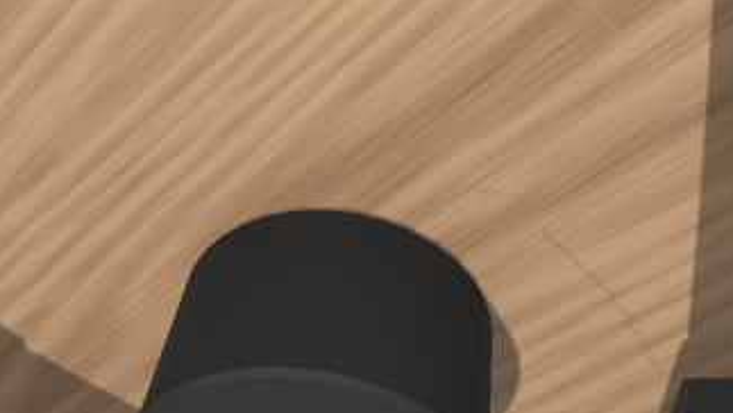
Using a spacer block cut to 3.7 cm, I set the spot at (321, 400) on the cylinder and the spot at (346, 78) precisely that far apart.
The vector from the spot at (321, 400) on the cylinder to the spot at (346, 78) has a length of 3.7 cm.
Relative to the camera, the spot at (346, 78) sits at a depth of 11.4 cm.
